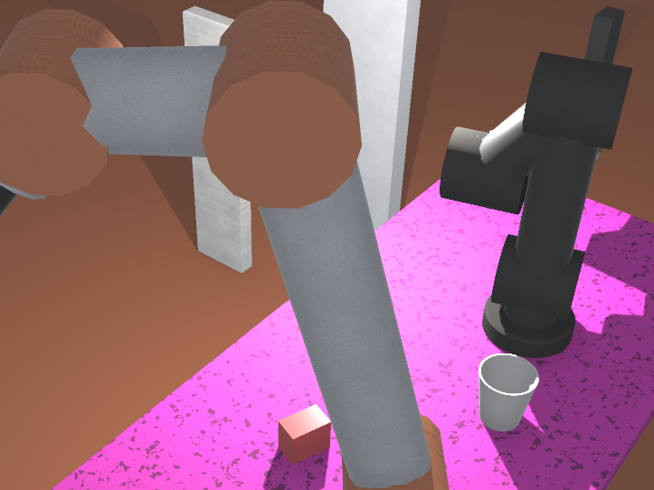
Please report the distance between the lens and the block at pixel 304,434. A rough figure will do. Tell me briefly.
Depth: 117 cm.
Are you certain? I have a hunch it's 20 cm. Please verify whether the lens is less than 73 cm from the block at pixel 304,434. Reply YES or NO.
NO.
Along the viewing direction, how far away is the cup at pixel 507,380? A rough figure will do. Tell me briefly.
Its depth is about 127 cm.
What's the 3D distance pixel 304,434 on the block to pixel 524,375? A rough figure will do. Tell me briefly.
Around 31 cm.
